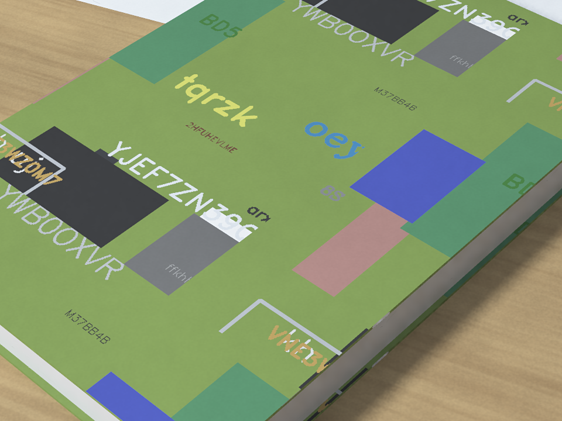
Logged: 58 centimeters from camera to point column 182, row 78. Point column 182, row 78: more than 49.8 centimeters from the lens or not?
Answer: yep
